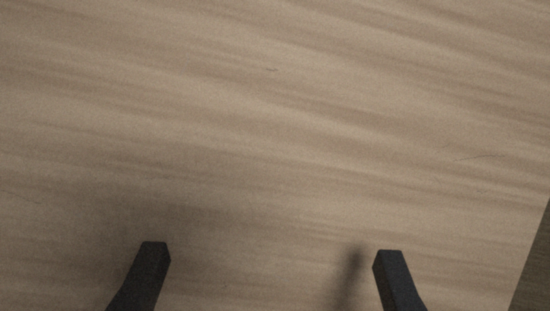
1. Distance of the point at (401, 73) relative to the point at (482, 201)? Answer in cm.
7.1
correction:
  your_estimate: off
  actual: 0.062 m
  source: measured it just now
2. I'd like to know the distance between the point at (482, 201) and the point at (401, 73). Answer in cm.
6.2
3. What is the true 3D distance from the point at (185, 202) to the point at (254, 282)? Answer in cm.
4.1
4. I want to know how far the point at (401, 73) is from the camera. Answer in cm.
10.6
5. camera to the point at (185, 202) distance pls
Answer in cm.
10.6
